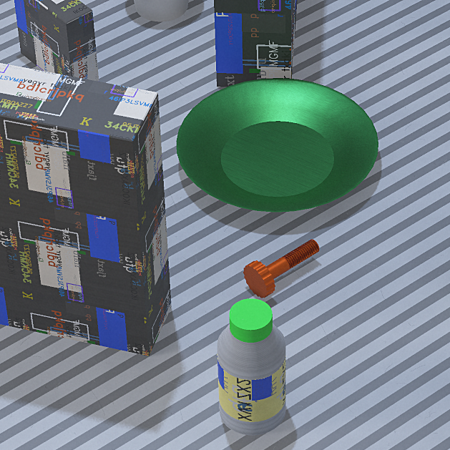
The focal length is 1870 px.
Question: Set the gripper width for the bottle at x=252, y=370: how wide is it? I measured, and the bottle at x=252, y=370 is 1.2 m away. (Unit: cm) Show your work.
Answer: Distance from the camera = 120.0 cm, as given
Edges: (217, 368), (285, 365)
Size in the image = sqrt((285 - 217)^2 + (368 - 365)^2) = 68 px
Physical size = distance from the camera * size in the image / focal length = 120.0 * 68 / 1870 = 4.4 cm
